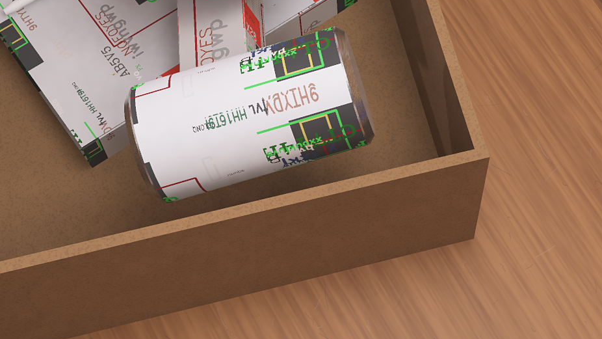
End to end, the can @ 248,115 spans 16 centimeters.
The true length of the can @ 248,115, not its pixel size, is 16 centimeters.
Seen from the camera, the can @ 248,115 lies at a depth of 82 centimeters.
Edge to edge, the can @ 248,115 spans 8 centimeters.
